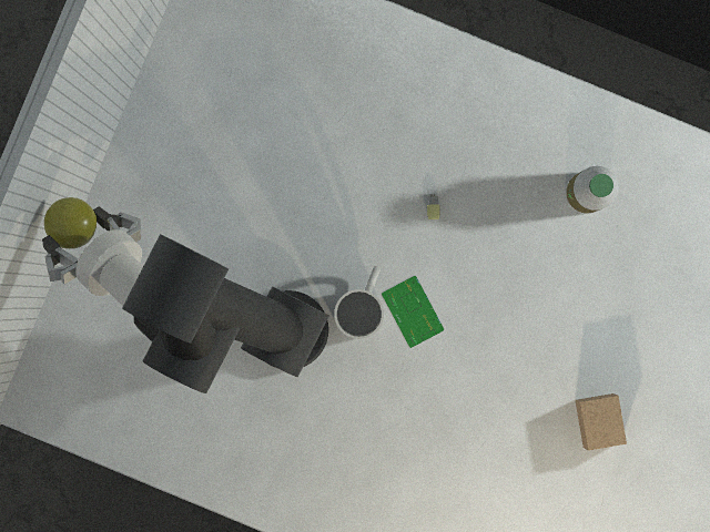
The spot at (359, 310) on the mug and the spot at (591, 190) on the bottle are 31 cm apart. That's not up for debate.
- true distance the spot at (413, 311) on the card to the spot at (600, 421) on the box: 24 cm
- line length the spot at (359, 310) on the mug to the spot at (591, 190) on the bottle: 31 cm
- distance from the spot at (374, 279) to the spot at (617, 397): 30 cm
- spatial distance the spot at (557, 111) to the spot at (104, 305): 55 cm
